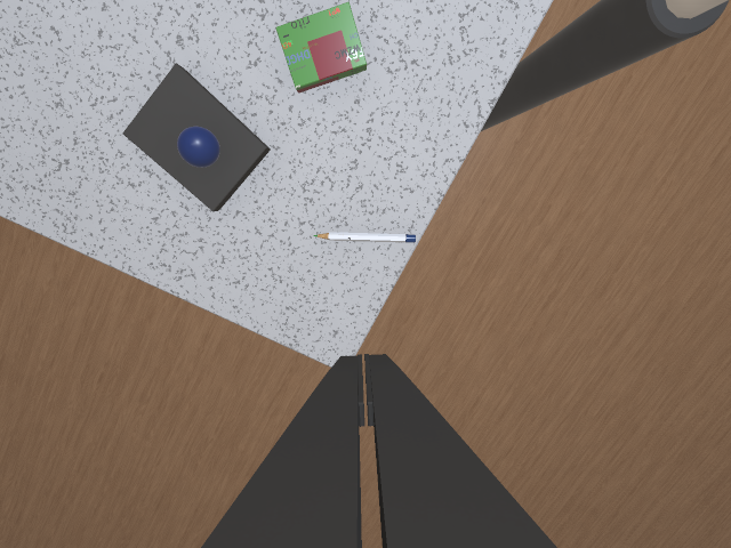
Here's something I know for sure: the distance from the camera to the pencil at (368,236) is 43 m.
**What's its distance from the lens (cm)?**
That 43 m doesn't fit this picture. I'd estimate 42.7 cm.

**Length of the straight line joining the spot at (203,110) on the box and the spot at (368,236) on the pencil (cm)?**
22 cm

